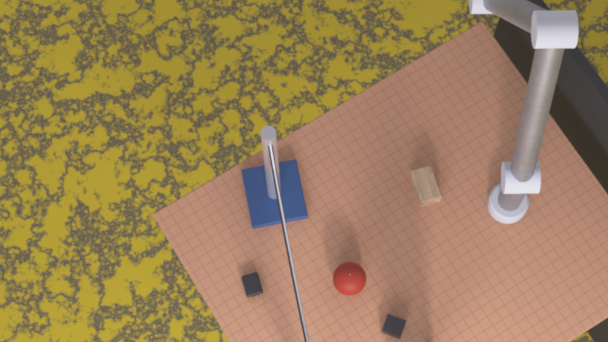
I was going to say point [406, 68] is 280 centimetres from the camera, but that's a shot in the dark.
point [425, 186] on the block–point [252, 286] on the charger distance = 37 centimetres
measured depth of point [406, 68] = 256 centimetres
